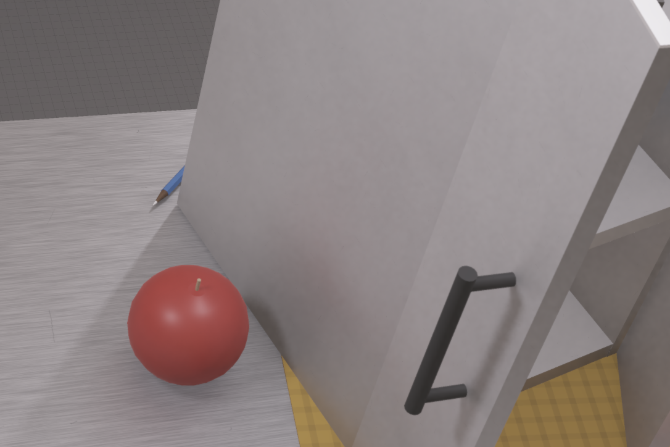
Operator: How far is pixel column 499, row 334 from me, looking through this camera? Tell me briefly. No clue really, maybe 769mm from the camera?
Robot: 980mm.
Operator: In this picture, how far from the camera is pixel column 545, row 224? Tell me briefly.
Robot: Its depth is about 917mm.
